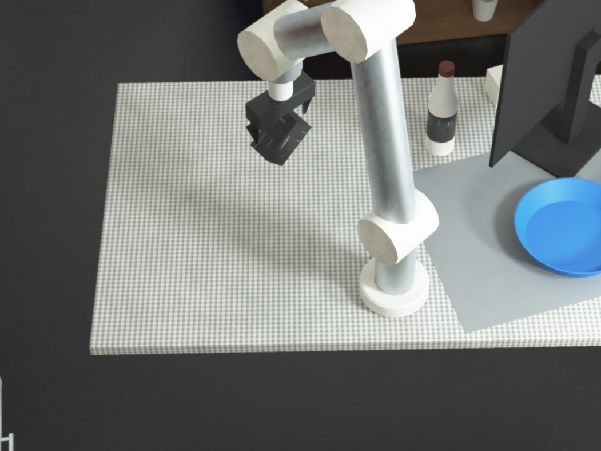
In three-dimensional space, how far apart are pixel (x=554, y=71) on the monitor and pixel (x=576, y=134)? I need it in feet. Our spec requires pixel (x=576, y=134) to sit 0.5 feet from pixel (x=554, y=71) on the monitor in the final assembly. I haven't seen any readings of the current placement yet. 0.9
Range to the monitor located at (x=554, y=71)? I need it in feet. 8.3
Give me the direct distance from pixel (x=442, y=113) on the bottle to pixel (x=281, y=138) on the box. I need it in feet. 1.2
